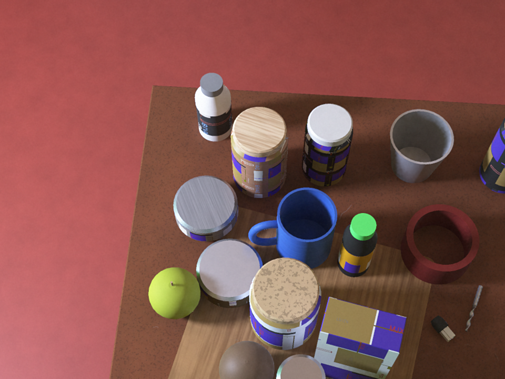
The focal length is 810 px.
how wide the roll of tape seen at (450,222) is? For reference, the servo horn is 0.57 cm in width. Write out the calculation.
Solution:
Depth ≈ 103.0 cm
Endpoints: (406, 228), (472, 260)
Apparent size = √((472 - 406)² + (260 - 228)²) = 73 px
True size = depth · apparent size / focal length = 103.0 · 73 / 810 = 9.3 cm
